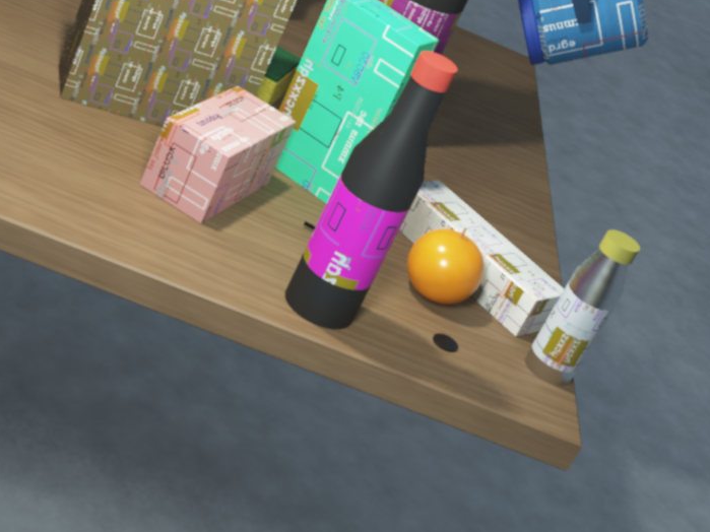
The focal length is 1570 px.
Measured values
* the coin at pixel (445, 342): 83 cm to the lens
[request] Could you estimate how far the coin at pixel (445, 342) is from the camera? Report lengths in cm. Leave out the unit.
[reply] 83
